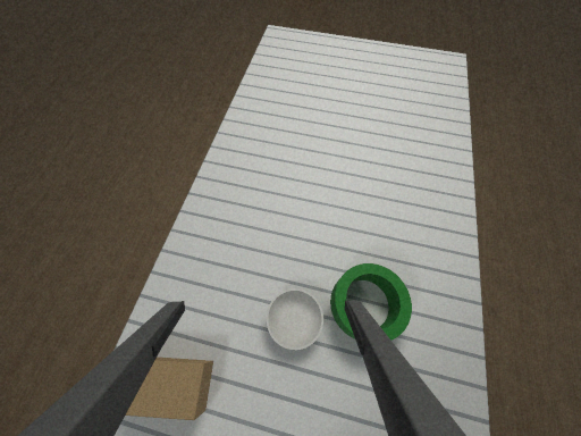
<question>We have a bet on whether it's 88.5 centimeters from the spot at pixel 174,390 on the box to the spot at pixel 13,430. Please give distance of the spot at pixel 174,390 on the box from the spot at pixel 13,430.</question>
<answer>131.1 centimeters</answer>
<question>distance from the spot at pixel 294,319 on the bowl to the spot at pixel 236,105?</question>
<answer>47.8 centimeters</answer>
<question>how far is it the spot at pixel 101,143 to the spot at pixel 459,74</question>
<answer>186.1 centimeters</answer>
